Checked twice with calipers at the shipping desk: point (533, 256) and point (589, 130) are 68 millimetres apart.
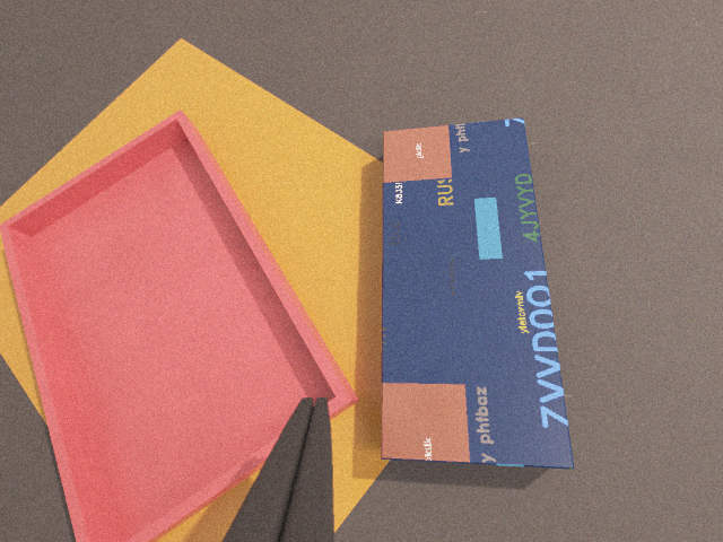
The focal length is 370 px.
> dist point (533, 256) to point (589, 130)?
68 millimetres
